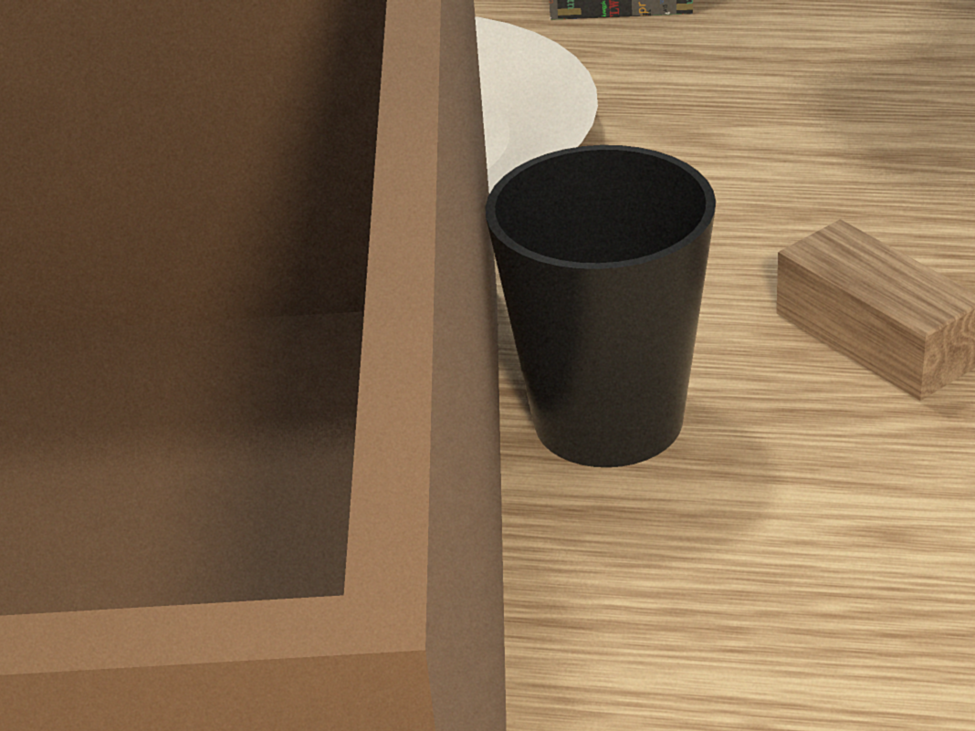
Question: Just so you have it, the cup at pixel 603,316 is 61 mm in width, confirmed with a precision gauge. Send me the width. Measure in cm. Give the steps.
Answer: Real span = 6.1 cm, as given
So the width is 6.1 cm.
